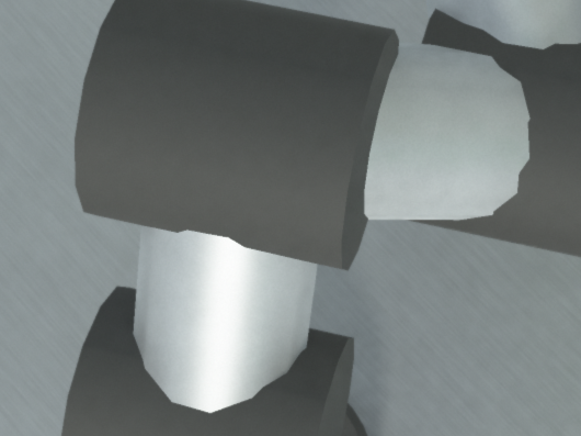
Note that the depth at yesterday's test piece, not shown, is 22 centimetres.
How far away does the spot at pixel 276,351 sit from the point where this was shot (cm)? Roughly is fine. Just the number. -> 50
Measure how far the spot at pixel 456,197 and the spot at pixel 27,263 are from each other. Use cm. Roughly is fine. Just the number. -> 31
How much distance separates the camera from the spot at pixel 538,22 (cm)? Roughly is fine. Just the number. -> 52
